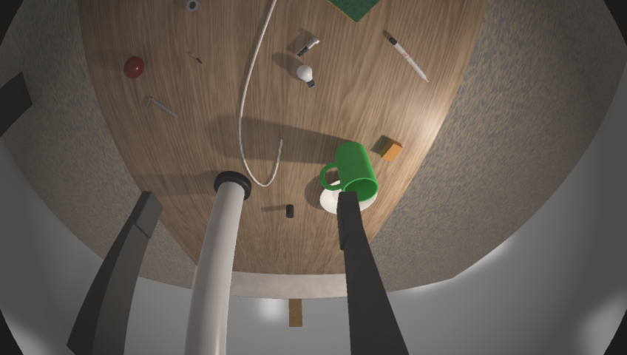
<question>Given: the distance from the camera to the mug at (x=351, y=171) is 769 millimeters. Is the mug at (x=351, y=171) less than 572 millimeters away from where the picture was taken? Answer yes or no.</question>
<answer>no</answer>
